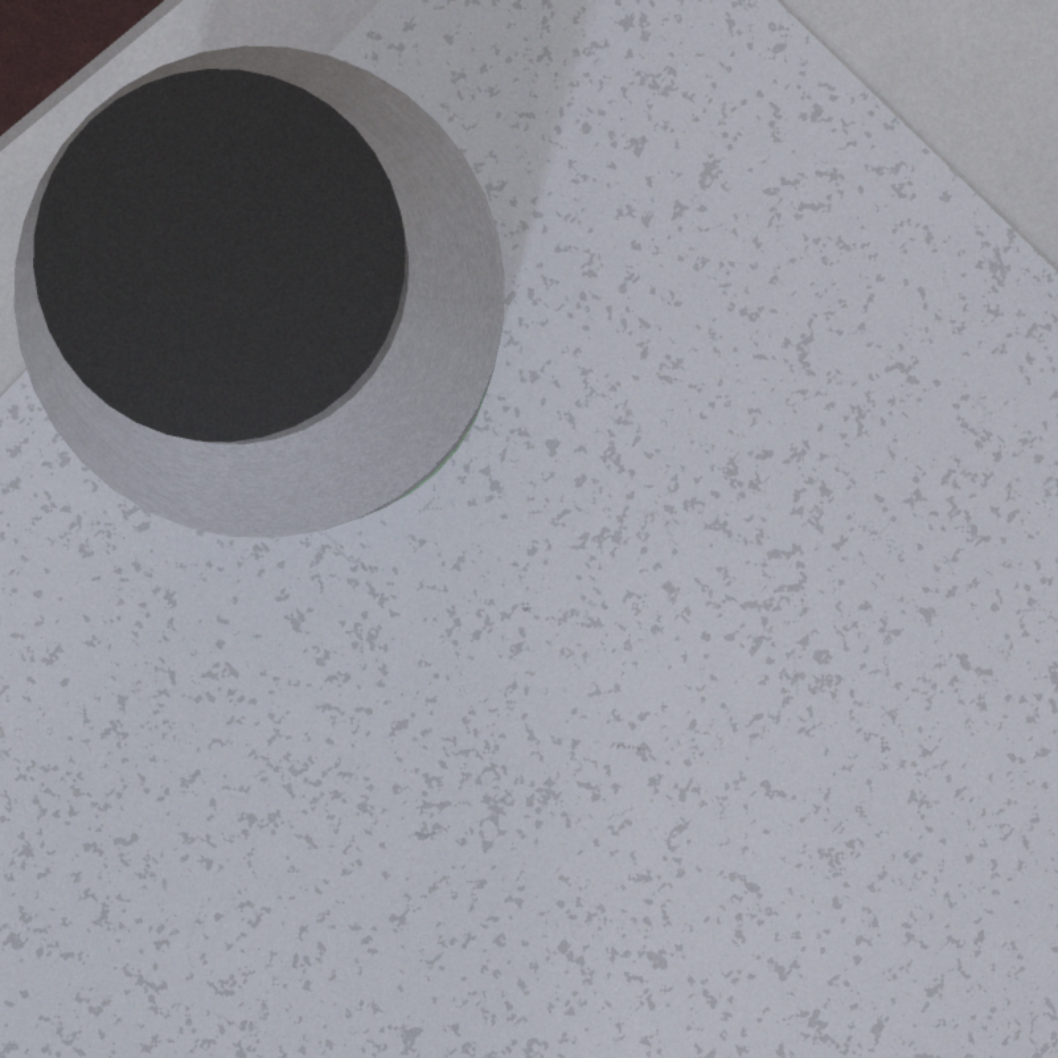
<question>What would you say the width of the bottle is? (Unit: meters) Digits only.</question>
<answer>0.046</answer>
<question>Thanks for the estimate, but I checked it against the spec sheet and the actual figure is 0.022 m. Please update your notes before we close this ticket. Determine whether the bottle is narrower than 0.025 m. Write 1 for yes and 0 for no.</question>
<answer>1</answer>
